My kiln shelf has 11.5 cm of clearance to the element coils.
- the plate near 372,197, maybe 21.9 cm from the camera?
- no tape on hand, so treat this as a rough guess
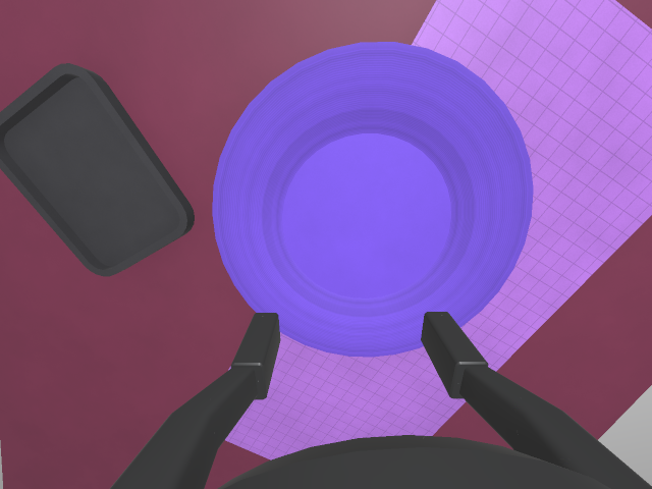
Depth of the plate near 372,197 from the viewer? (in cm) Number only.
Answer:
18
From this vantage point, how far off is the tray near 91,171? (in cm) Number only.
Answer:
18.6
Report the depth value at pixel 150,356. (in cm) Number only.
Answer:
23.8
